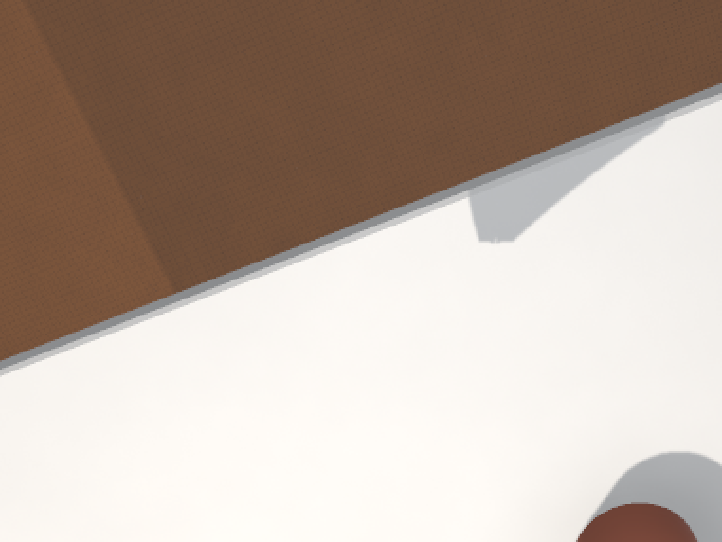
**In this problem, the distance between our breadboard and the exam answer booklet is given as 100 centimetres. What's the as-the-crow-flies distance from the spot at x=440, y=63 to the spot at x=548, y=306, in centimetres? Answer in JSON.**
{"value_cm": 78}

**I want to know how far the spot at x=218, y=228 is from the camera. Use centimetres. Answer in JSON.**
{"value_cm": 106}

